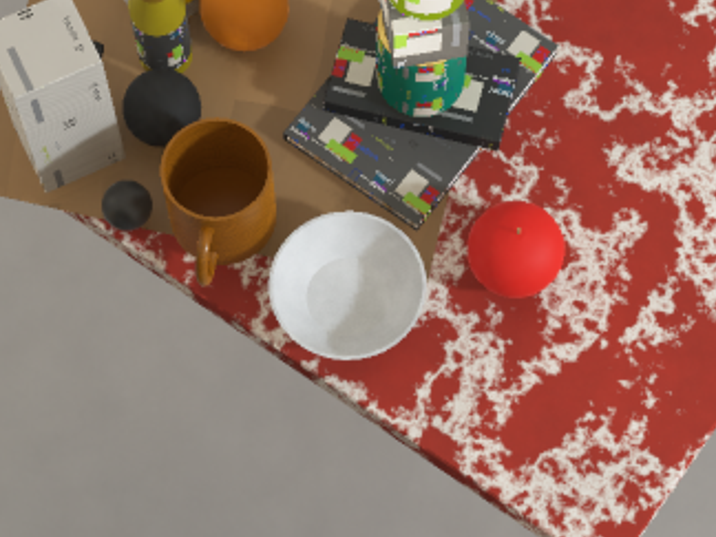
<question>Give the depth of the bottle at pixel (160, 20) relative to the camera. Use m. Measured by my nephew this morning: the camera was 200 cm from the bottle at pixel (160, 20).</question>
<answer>2 m</answer>
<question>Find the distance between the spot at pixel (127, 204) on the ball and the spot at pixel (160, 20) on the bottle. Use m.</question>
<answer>0.15 m</answer>
